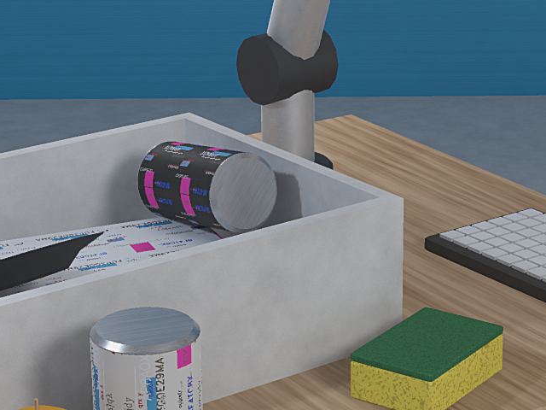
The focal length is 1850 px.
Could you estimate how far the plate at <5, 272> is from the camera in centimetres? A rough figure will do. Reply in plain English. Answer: The plate at <5, 272> sits about 133 centimeters away.
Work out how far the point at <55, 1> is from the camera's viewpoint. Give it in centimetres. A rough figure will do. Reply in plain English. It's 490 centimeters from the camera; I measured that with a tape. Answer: Based on your figure, 490 centimeters.
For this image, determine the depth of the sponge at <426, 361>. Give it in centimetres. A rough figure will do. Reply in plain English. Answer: That's 141 centimeters.
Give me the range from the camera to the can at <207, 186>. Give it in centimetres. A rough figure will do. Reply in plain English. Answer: That's 155 centimeters.
